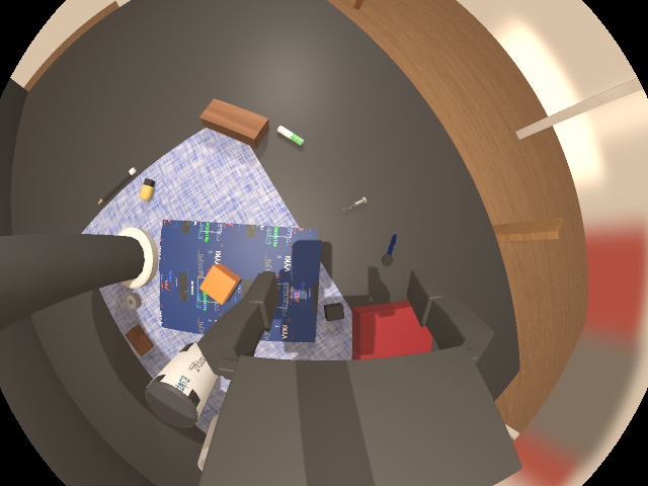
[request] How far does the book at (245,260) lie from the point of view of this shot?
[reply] approx. 26.6 centimeters
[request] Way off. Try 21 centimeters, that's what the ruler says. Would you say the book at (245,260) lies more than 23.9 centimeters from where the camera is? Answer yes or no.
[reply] no
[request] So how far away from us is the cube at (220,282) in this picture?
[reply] approx. 18 centimeters
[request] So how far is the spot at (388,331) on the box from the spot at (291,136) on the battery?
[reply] approx. 24.5 centimeters
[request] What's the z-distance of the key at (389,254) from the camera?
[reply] approx. 25.5 centimeters
